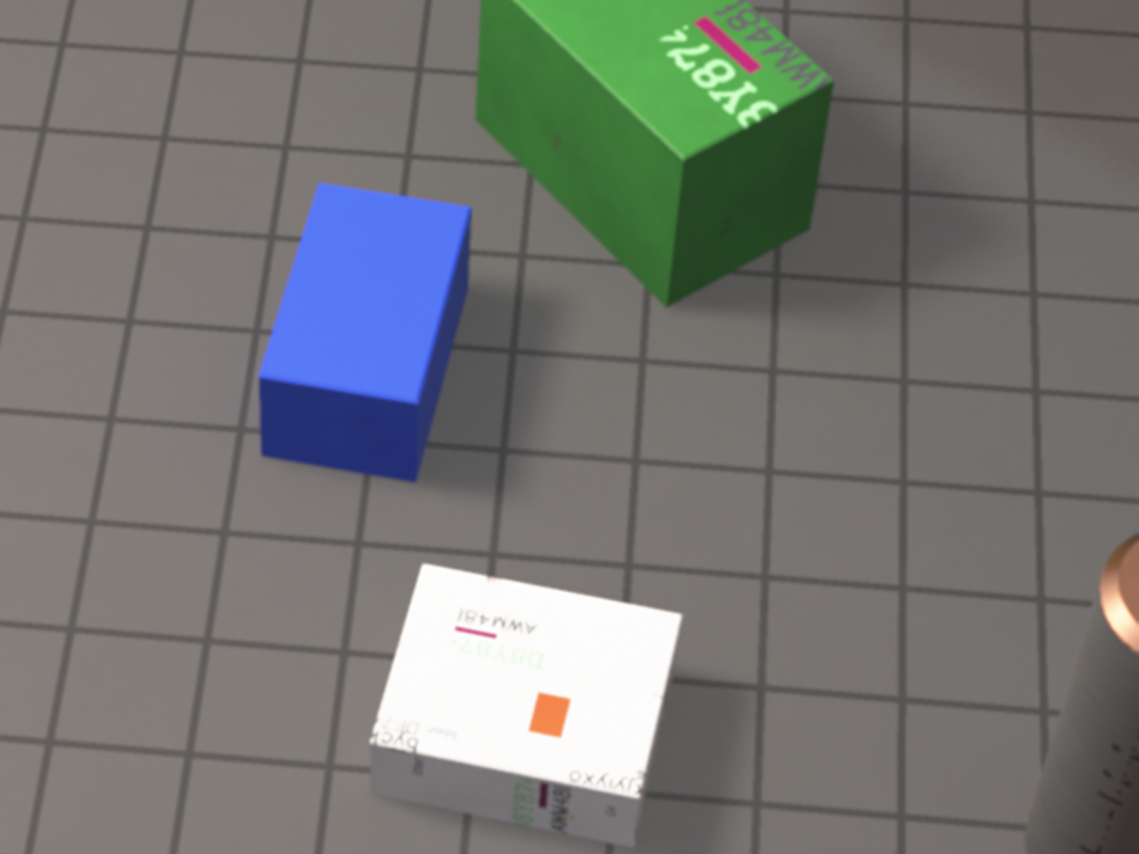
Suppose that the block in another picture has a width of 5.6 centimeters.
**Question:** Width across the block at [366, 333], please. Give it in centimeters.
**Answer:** 5.9 centimeters wide.

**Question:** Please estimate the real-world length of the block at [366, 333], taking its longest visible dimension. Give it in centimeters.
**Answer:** 9.8 centimeters or so.

